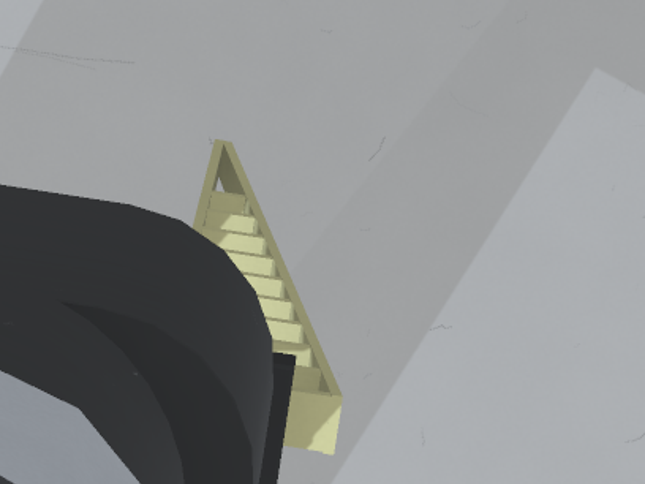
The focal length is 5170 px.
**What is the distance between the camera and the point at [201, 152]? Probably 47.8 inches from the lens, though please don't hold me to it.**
The distance from the camera to the point at [201, 152] is 40.7 inches.

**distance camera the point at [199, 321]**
The camera sees the point at [199, 321] at a depth of 26.5 inches.

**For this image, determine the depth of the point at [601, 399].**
The range from the camera to the point at [601, 399] is 39.9 inches.

